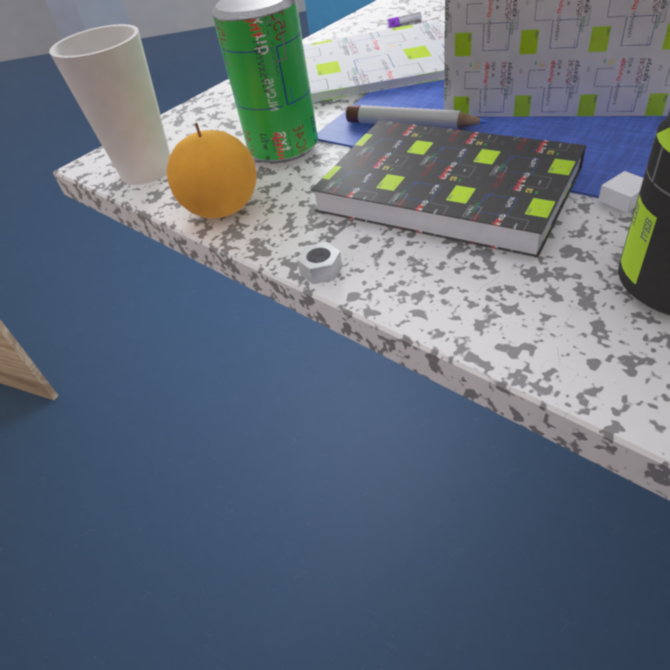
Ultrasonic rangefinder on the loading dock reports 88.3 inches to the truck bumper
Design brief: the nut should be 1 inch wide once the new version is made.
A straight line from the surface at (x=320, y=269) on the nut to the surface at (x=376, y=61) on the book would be 13.9 inches long.
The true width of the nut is 1.1 inches.
